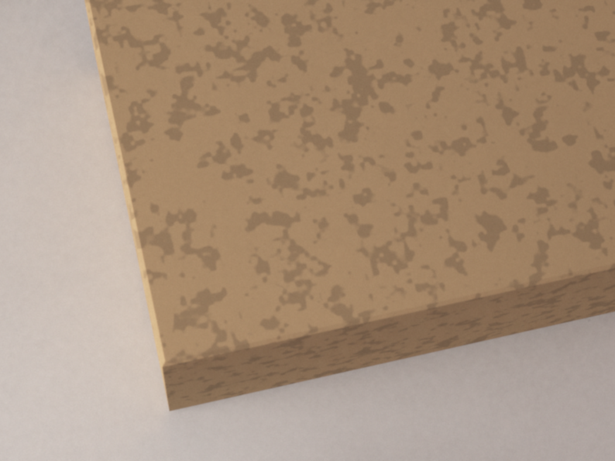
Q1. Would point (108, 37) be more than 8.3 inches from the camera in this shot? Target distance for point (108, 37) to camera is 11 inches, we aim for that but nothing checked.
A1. Yes

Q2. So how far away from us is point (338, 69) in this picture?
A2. 10.1 inches

